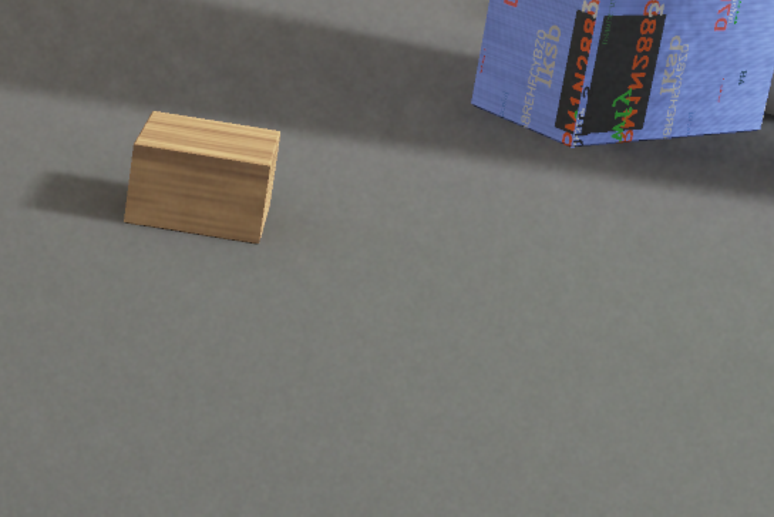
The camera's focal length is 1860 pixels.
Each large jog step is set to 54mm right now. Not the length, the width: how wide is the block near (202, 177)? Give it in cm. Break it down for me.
Distance from the camera: about 43.0 cm
Edges: (131, 165), (270, 188)
Size in the image = sqrt((270 - 131)^2 + (188 - 165)^2) = 141 px
Actual size = distance from the camera * size in the image / focal length = 43.0 * 141 / 1860 = 3.3 cm
